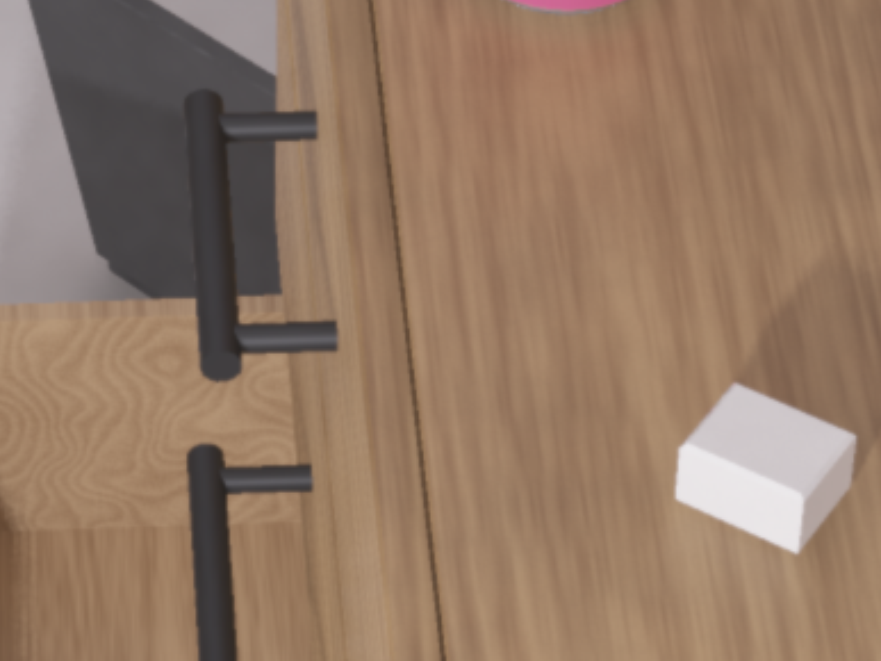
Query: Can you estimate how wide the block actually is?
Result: About 3.5 centimeters
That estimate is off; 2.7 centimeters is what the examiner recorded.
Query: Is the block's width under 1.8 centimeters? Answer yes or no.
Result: No
